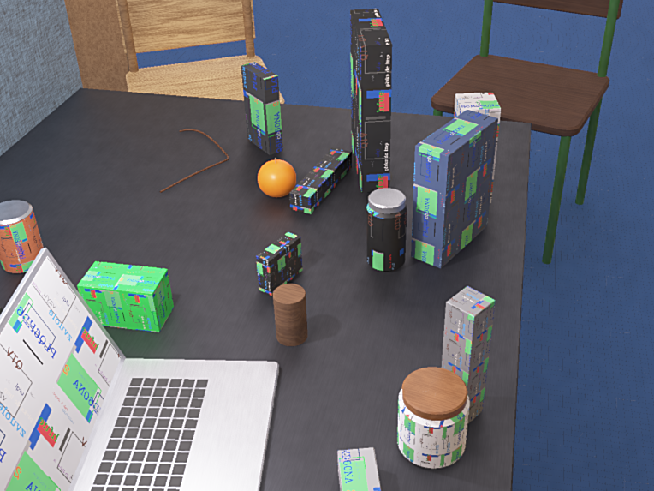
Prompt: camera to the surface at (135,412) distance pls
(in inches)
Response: 43.3

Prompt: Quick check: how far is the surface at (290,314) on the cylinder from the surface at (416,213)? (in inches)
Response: 12

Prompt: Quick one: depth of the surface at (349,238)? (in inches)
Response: 57.2

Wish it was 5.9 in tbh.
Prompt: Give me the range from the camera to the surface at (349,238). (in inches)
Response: 57.2

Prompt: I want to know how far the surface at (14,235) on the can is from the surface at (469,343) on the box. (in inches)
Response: 31.4

